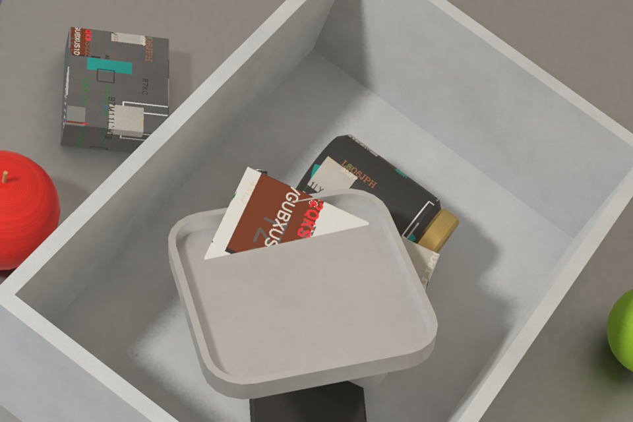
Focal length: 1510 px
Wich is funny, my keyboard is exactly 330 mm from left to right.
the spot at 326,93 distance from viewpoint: 1117 mm
